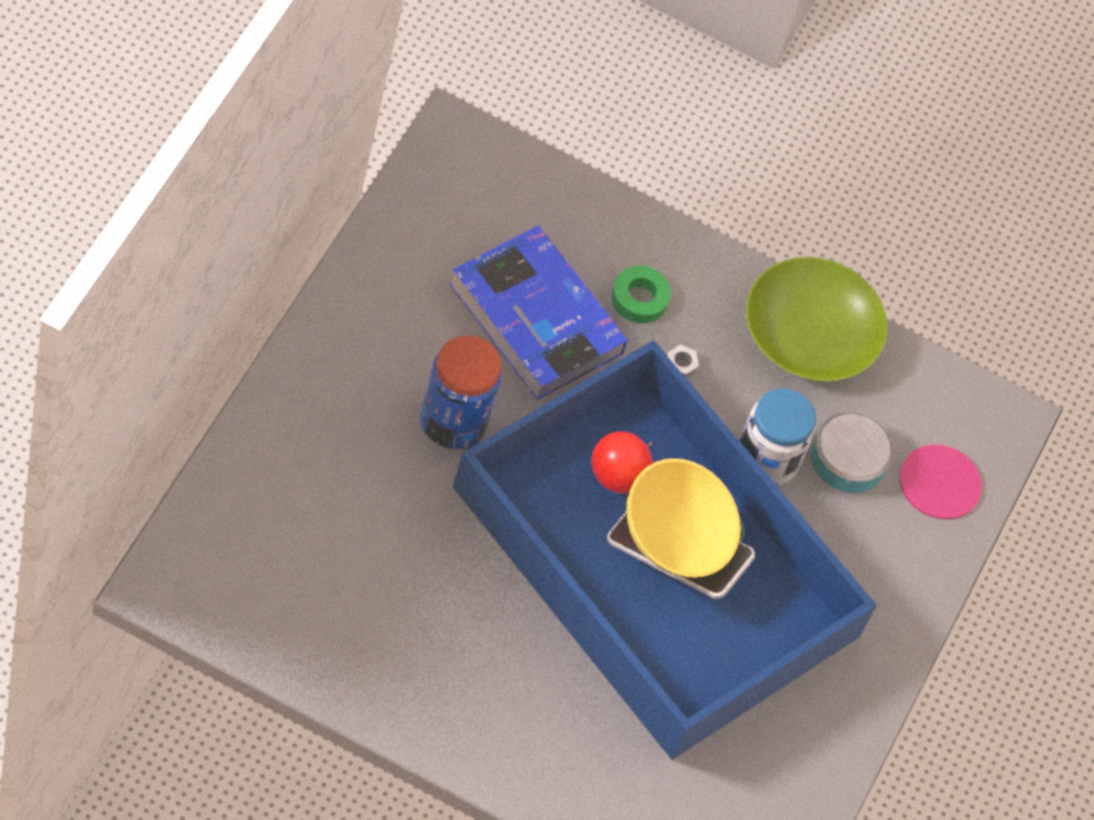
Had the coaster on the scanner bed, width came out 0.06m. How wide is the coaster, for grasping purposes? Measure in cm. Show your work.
Real span = 6.0 cm (given)
No estimate is needed, so the answer is 6.0 cm.
